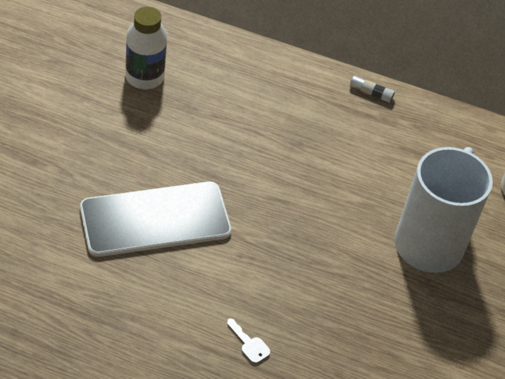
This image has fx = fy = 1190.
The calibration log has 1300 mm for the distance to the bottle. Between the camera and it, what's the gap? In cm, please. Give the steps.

Depth = 130.0 cm (from the question)
There's nothing to calculate: the depth is 130.0 cm.
